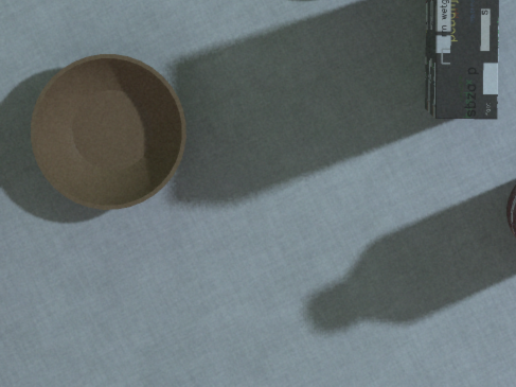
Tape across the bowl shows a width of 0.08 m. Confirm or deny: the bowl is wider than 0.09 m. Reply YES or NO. NO.
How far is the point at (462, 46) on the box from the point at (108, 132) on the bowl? 0.24 m.
